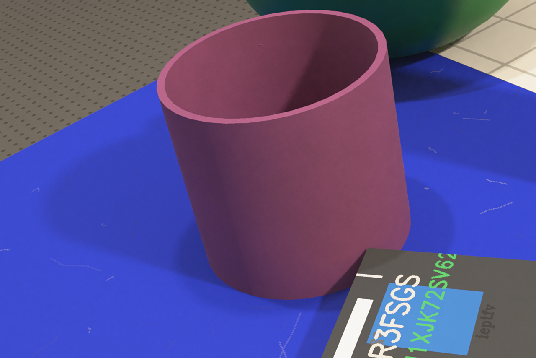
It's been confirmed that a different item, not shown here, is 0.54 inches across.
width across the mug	3 inches
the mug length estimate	5 inches
